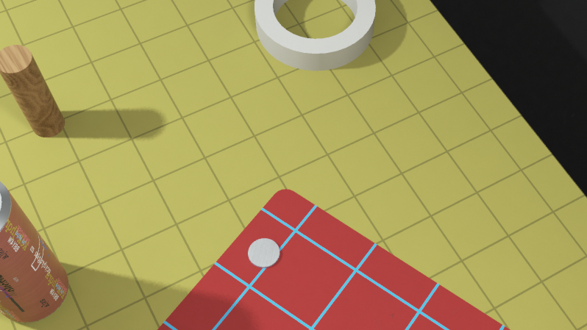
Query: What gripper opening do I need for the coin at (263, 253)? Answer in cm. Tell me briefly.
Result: 2.4cm
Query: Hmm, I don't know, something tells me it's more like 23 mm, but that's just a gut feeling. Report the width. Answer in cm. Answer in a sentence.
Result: It's about 2.4cm across.
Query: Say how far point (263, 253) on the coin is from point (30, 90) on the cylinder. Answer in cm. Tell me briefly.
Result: 21.6cm or so.
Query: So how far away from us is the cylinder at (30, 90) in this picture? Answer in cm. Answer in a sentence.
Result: The depth is 59.4cm.
